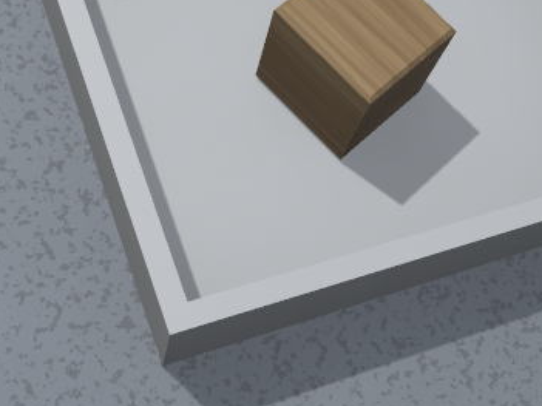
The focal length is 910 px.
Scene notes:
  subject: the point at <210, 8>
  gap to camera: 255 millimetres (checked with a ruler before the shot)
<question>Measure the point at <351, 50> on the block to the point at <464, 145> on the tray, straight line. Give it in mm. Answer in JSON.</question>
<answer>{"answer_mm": 52}</answer>
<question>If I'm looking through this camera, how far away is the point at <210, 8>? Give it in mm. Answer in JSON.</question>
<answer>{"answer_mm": 255}</answer>
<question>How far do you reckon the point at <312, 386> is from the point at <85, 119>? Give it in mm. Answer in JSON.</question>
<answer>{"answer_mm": 86}</answer>
